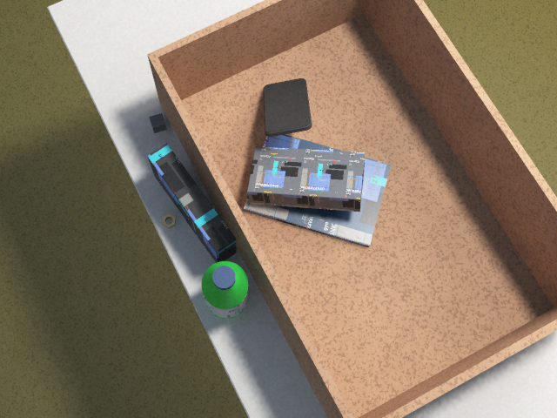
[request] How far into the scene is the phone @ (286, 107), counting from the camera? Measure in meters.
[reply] 1.102 m, roughly.
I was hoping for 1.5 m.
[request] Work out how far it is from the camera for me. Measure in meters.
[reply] That's 1.102 m.
